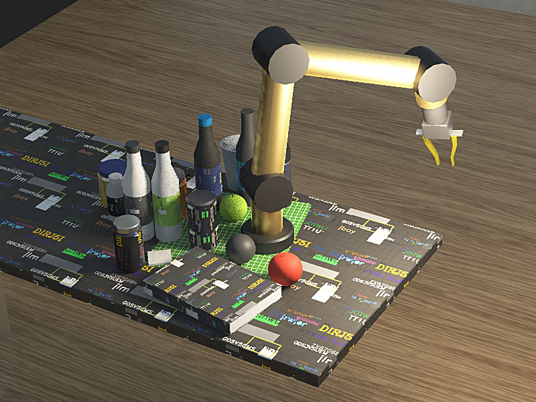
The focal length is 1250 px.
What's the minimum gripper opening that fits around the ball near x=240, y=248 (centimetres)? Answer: 6 centimeters
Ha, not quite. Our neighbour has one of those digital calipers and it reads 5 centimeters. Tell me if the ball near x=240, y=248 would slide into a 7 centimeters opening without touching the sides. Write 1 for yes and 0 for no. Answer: 1
